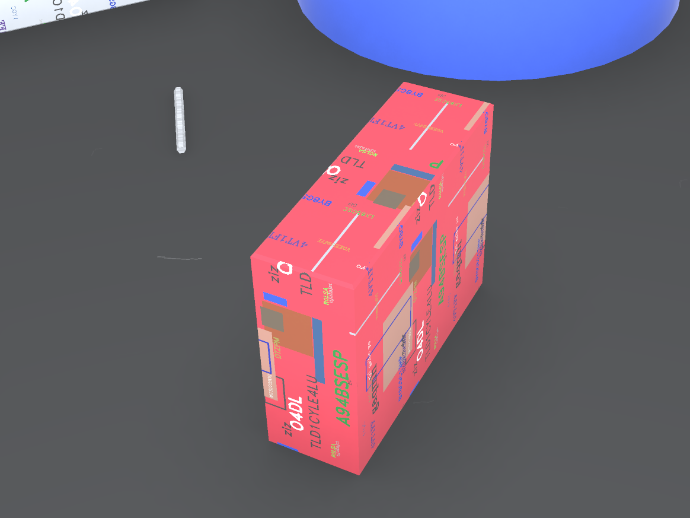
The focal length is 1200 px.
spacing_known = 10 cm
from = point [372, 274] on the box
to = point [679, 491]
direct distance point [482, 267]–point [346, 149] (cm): 7
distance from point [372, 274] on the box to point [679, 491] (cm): 10
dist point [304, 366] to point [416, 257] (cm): 4
